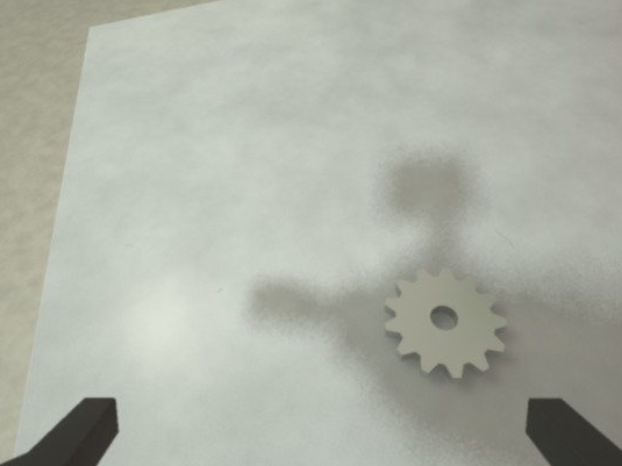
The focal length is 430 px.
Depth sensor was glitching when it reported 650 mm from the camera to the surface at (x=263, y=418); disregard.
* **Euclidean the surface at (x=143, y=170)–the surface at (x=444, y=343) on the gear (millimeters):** 243
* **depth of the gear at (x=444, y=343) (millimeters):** 219
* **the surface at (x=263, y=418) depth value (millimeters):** 213
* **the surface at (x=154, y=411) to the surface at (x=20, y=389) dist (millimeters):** 1152
